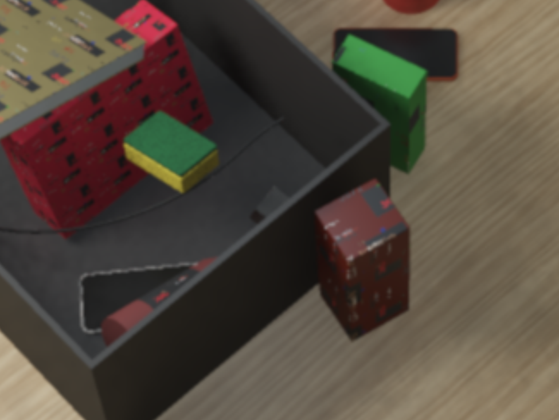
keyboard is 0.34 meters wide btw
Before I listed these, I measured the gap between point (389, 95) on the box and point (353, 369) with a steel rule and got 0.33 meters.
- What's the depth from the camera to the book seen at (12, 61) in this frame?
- 2.66 meters.
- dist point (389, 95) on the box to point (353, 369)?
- 0.33 meters.
